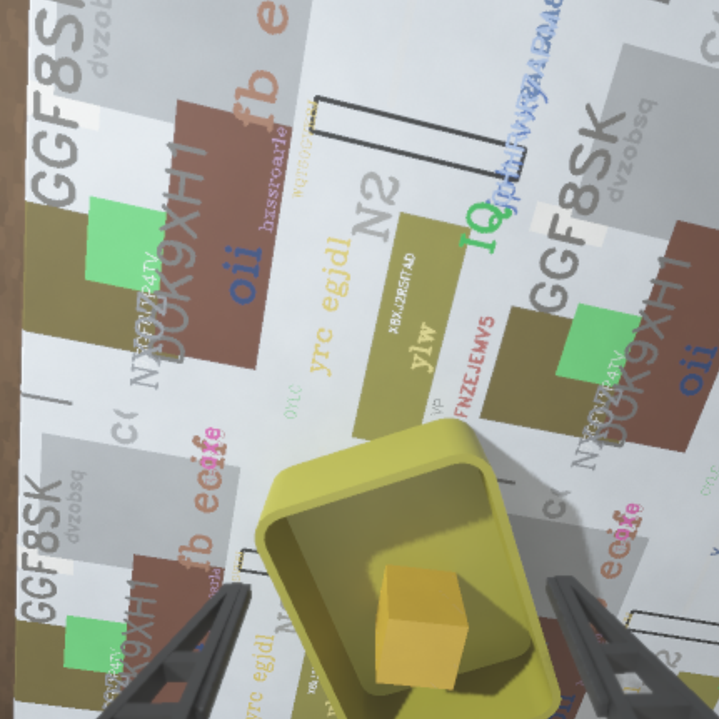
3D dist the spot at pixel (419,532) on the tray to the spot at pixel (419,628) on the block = 43mm
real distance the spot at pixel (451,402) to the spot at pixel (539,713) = 158mm
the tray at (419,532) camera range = 256mm
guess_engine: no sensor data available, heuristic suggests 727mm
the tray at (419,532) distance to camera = 256mm
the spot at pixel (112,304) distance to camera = 229mm
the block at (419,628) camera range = 227mm
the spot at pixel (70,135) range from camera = 211mm
